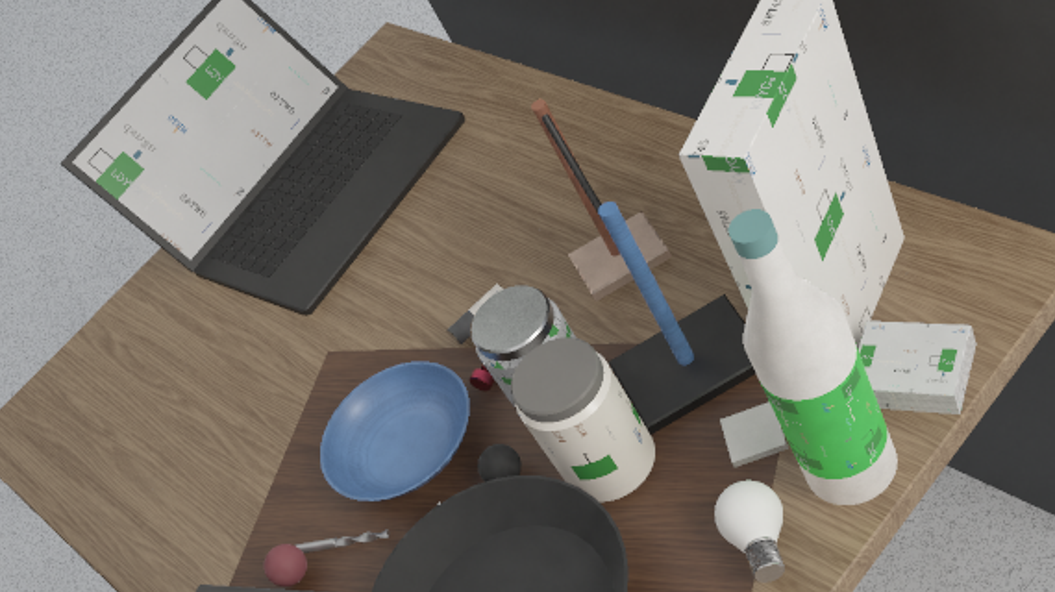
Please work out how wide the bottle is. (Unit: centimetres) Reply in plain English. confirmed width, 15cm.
15cm wide.

